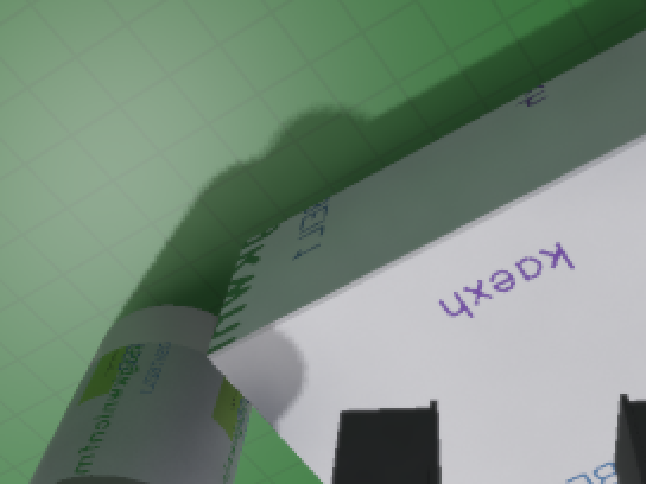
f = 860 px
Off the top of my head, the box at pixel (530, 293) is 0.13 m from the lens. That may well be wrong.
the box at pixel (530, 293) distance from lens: 0.177 m.
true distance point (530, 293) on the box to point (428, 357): 0.027 m.
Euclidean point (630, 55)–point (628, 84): 0.013 m.
